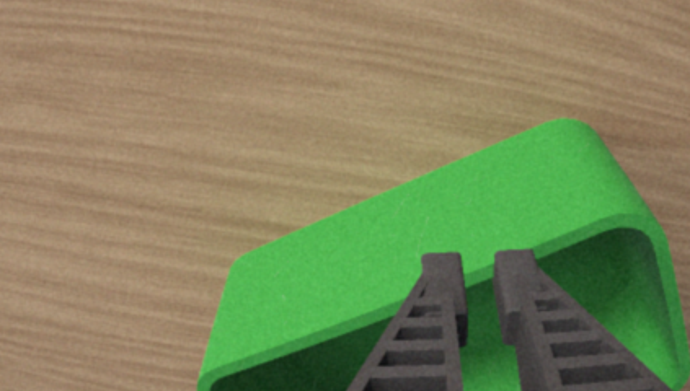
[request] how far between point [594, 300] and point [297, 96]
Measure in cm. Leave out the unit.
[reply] 12
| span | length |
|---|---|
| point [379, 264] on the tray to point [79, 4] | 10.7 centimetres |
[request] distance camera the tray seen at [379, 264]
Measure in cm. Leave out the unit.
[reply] 14.4
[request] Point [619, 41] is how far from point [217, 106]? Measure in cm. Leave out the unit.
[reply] 11.1
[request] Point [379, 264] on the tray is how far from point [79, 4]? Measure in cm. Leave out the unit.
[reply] 10.7
